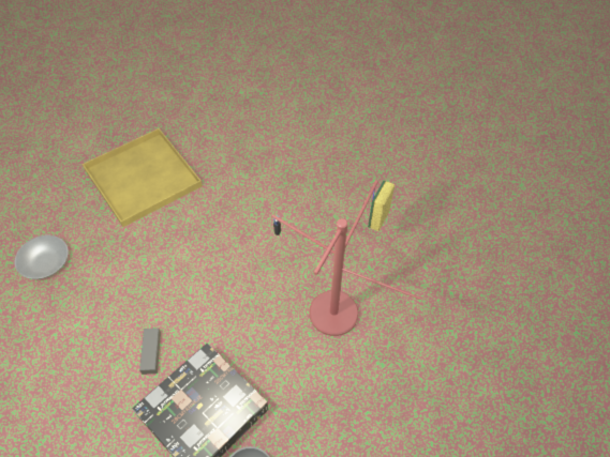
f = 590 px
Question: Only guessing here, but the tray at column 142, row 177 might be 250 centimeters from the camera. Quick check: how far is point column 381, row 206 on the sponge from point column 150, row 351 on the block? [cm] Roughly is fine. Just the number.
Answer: 58

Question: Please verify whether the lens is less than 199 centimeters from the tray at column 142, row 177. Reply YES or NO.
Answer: YES

